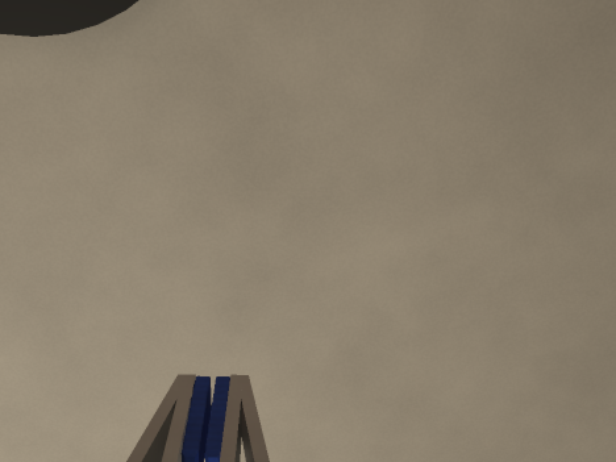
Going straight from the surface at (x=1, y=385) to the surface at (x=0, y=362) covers 0.009 meters.
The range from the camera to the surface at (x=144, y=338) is 0.217 meters.
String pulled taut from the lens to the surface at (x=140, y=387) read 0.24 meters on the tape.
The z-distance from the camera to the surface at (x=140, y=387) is 0.24 meters.
